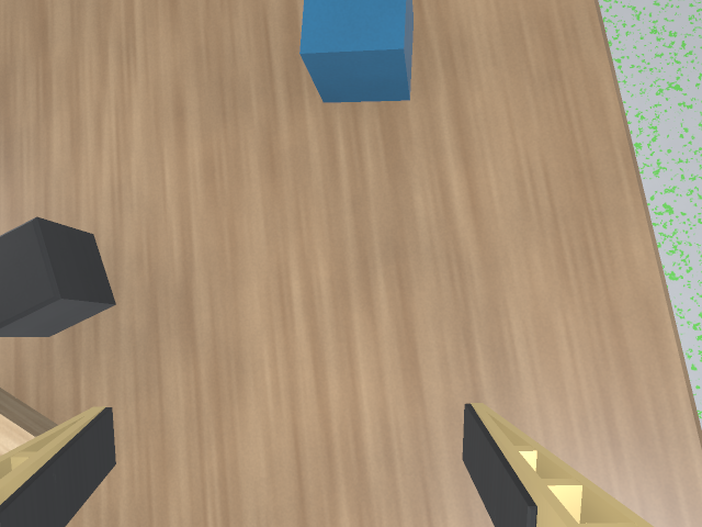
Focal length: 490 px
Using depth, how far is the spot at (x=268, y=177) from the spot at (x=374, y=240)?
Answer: ~4.1 cm
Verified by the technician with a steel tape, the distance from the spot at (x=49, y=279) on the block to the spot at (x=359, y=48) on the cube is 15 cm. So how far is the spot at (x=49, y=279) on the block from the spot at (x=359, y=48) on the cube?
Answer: 15 cm
